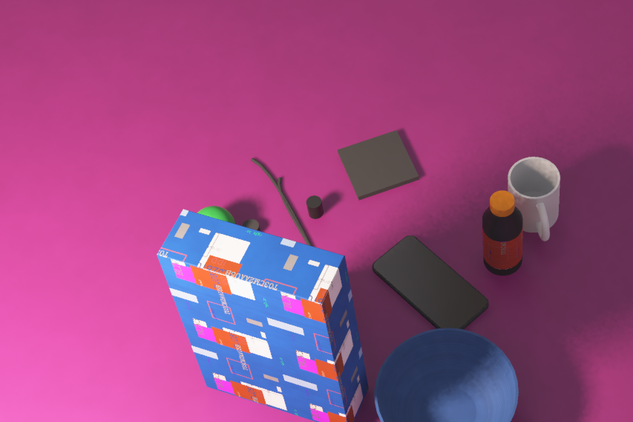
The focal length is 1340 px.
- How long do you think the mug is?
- Roughly 0.1 m.
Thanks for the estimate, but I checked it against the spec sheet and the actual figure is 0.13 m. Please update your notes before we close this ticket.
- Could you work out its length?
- It's 0.13 m long.
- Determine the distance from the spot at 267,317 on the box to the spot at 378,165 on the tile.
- It comes to 0.58 m.
